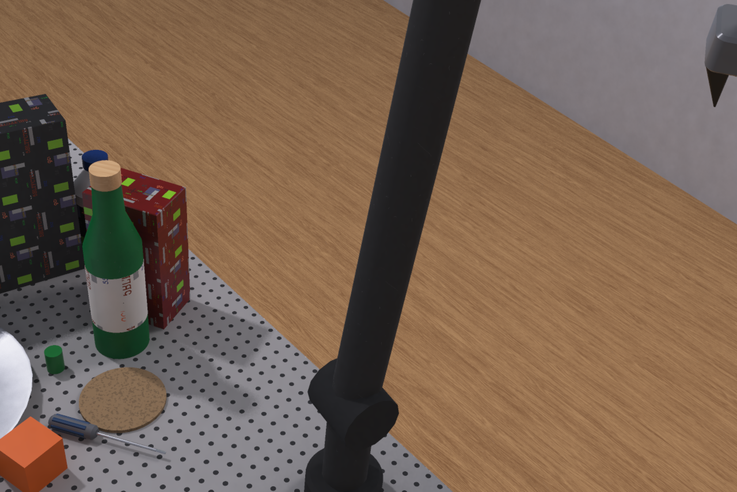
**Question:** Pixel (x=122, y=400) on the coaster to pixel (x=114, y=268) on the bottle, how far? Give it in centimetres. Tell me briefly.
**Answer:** approx 14.1 centimetres

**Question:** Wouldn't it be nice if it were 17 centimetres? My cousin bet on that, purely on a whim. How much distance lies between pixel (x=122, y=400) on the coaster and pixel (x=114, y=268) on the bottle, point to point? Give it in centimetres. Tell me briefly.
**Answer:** Approximately 14.1 centimetres.

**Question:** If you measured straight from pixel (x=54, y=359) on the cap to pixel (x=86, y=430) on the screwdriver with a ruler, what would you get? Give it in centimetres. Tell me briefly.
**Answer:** Around 10.2 centimetres, point to point.

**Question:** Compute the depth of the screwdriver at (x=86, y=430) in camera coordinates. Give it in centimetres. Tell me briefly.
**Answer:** Estimated at 88.9 centimetres.

